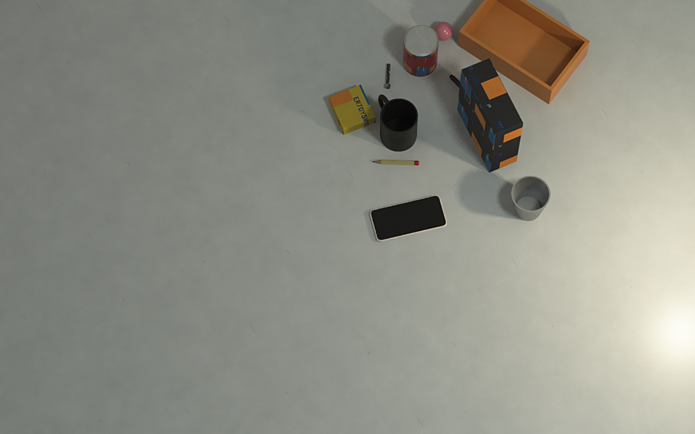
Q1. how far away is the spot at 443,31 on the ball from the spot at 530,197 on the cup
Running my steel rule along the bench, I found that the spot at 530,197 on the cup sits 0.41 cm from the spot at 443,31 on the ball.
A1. That 0.41 cm doesn't fit this picture. I'd estimate 0.41m.

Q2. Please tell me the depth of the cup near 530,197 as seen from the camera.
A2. Around 4.18m.

